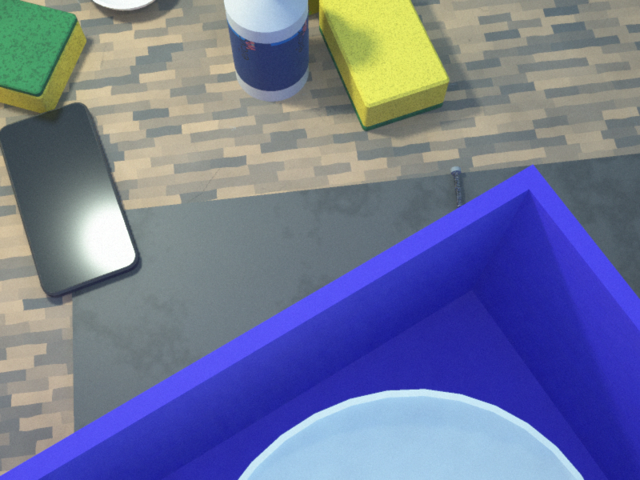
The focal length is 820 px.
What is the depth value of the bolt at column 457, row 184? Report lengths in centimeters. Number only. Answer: 61
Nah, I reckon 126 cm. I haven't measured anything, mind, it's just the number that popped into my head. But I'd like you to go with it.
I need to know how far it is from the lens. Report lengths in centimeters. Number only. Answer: 61
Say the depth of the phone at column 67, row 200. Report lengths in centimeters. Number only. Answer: 60
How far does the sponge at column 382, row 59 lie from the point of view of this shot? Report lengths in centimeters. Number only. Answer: 61
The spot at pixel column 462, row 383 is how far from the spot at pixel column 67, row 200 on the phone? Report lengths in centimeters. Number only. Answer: 31
